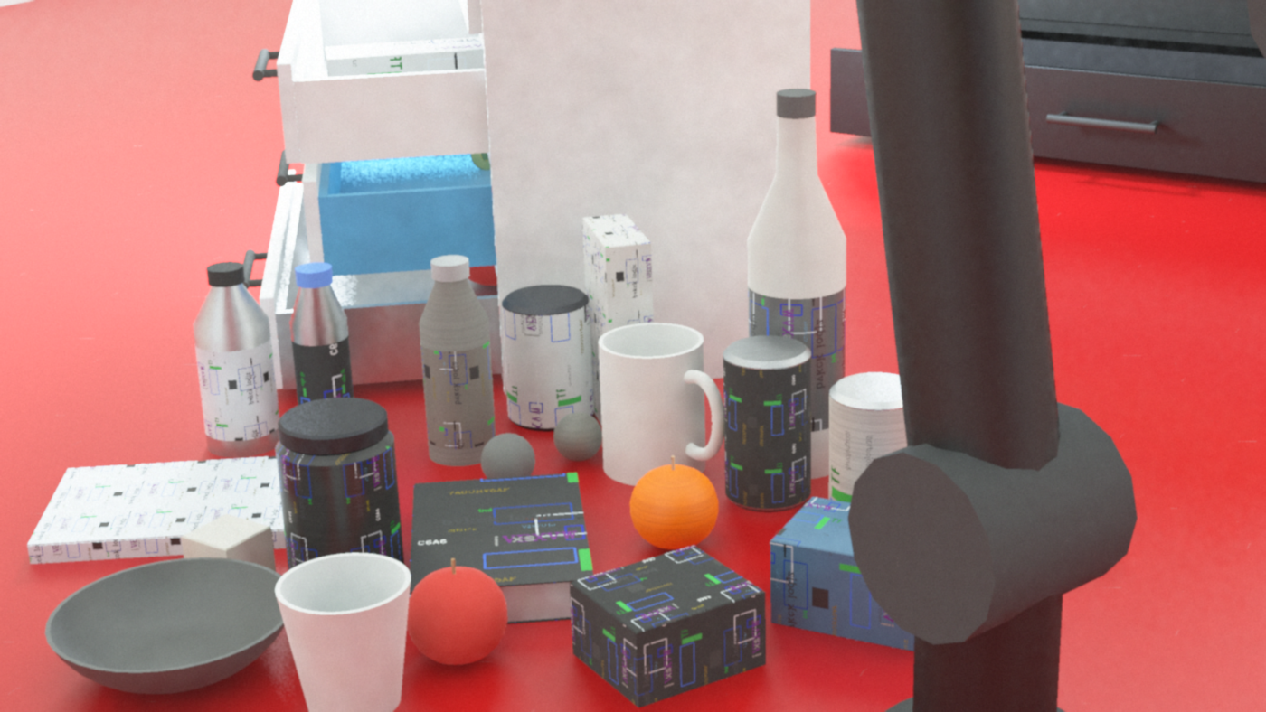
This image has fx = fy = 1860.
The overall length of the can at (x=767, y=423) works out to 13.3 cm.
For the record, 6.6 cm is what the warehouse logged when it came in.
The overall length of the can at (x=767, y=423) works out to 6.6 cm.
